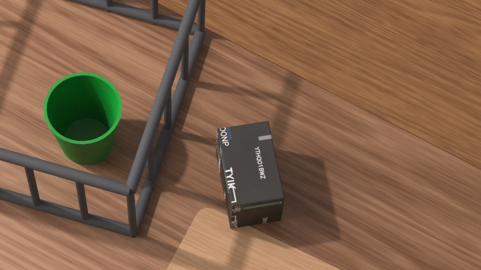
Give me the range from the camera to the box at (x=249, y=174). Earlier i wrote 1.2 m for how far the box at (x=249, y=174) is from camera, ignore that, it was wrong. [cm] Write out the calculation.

Real size ≈ 9.5 cm
Endpoints: (240, 125), (259, 224)
Size in the image = √((259 − 240)² + (224 − 125)²) = 101 px
Focal length ≈ 1630 px
Depth = focal length × real size ÷ size in the image = 1630 × 9.5 ÷ 101 = 153.3 cm
